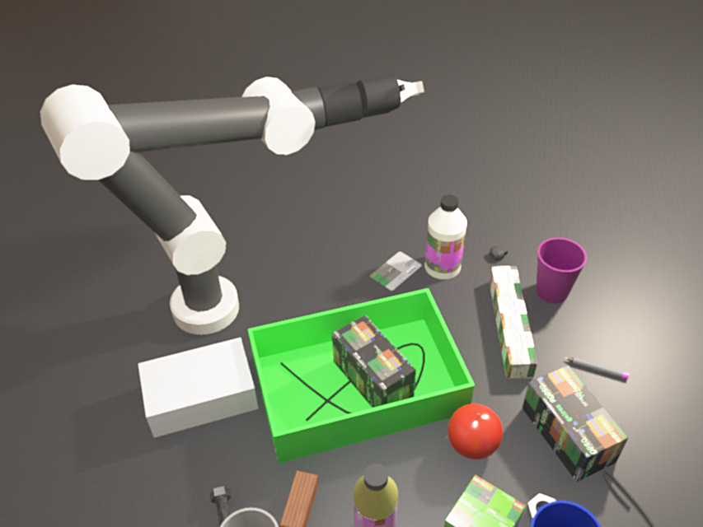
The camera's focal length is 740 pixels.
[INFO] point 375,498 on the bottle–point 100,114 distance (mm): 584
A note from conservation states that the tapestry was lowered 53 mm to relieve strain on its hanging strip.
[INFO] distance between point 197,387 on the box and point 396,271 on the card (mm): 428
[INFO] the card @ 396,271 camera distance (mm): 1349
